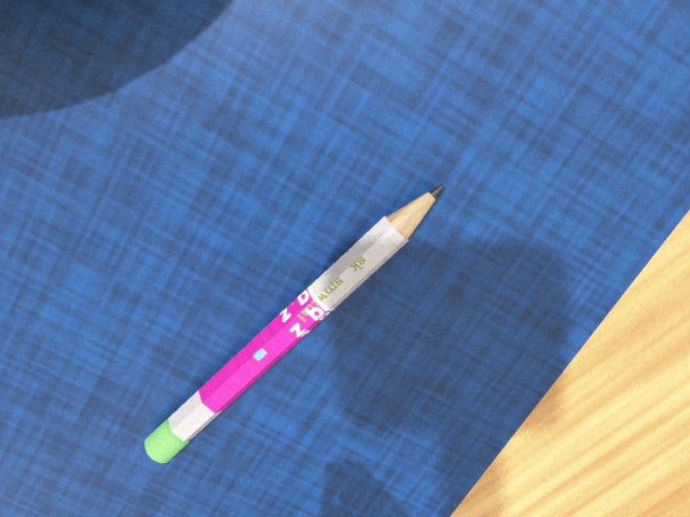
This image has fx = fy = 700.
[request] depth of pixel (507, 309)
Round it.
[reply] Depth: 18 centimetres.
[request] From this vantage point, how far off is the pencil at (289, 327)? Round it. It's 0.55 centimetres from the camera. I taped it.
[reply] About 17 centimetres, going by the photo. Is 0.55 centimetres a typo?
